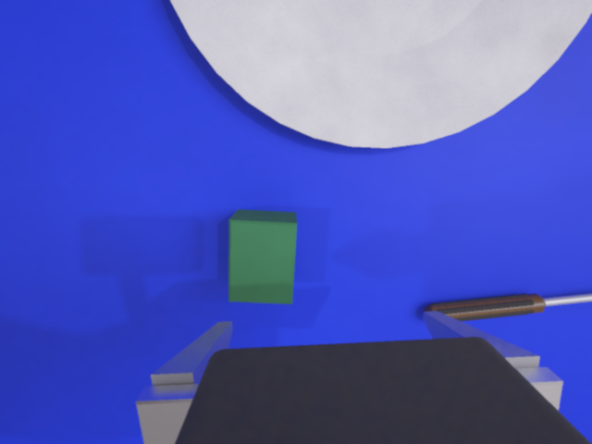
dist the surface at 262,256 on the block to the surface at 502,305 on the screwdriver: 6.3 inches
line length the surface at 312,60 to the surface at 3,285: 9.5 inches
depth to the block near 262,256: 6.7 inches
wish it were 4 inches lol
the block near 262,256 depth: 6.7 inches
